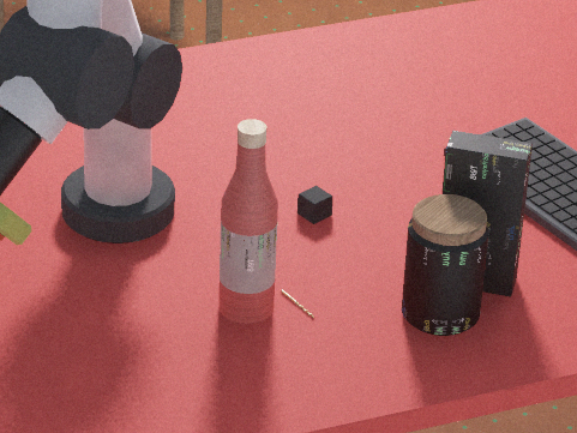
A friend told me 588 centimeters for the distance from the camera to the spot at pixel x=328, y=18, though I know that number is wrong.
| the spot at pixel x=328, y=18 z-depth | 445 centimeters. |
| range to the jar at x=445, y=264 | 234 centimeters. |
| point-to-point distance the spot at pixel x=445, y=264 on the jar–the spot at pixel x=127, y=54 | 40 centimeters. |
